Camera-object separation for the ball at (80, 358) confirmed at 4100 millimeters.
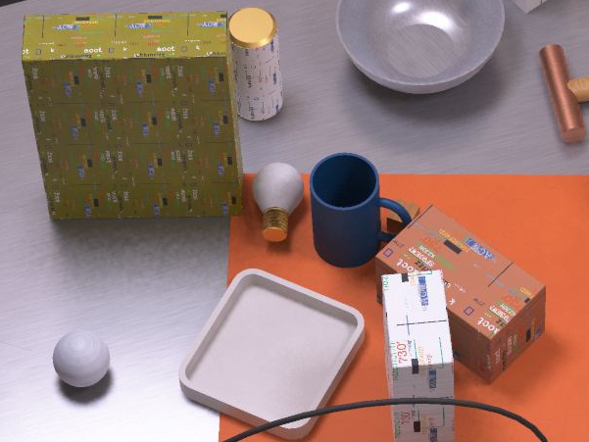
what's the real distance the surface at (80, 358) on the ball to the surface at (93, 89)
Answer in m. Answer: about 0.32m
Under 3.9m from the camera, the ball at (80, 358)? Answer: no
